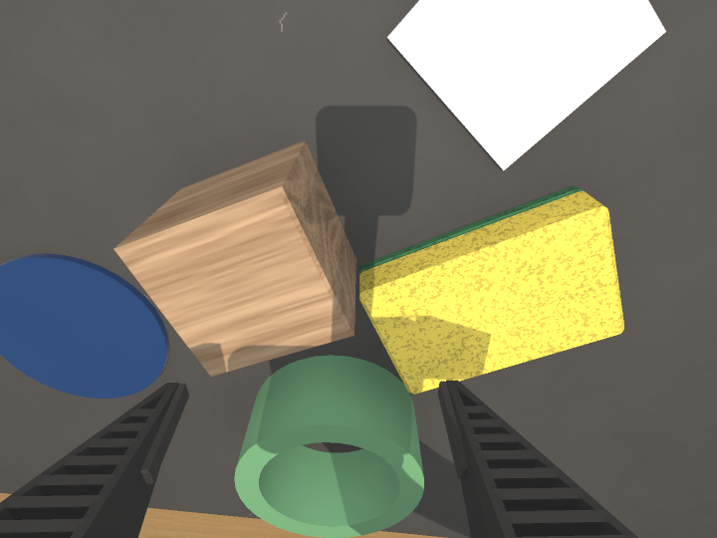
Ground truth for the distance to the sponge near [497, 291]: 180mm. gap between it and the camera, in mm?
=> 180
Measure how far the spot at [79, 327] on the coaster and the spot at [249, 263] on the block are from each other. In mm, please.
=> 149
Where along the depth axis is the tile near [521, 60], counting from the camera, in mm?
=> 155
